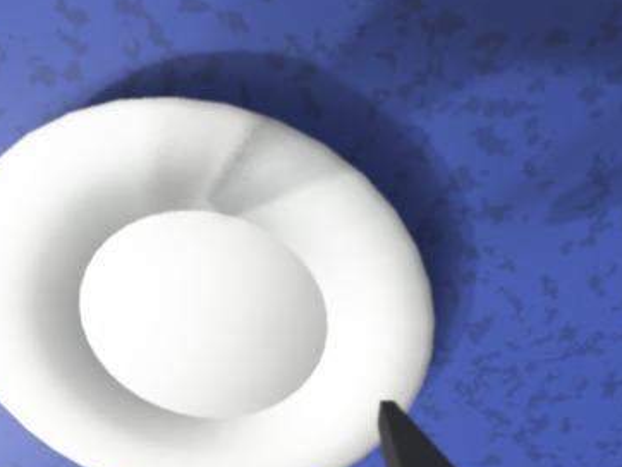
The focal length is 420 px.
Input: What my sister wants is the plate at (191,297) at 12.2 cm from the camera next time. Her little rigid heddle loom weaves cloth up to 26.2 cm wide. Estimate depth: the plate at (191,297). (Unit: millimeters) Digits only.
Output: 158
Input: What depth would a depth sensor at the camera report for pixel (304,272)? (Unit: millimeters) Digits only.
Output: 154
